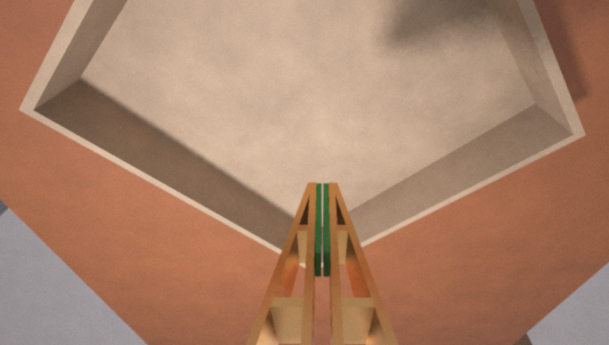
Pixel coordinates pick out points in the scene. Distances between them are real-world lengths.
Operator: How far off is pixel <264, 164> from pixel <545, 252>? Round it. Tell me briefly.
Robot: About 44 centimeters.
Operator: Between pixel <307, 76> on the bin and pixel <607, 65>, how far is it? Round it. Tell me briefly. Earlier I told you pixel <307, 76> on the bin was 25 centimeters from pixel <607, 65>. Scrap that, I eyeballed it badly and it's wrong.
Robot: roughly 26 centimeters
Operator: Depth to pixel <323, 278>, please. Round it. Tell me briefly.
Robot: Approximately 48 centimeters.
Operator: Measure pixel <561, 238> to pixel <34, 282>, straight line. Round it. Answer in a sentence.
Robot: The distance is about 296 centimeters.
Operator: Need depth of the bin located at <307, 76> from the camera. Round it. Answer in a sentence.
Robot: Its depth is about 24 centimeters.
